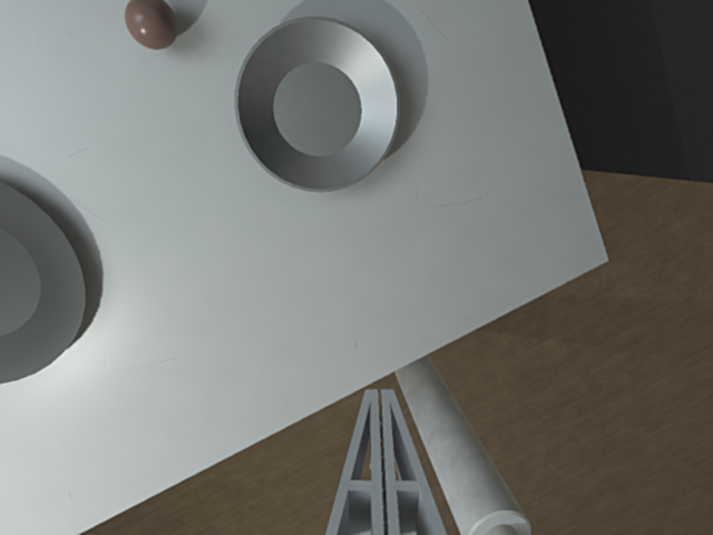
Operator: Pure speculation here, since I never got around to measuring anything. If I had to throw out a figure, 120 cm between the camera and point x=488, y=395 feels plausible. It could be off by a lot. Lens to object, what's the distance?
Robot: 152.3 cm
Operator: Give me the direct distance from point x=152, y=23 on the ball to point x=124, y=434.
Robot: 41.1 cm
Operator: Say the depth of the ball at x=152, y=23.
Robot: 33.2 cm
